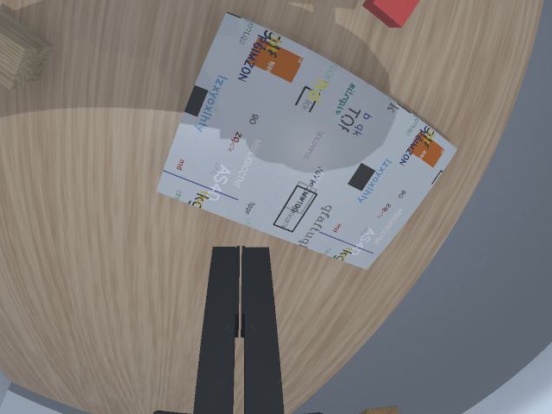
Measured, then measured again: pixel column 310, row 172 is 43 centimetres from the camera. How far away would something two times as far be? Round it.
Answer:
86 centimetres.
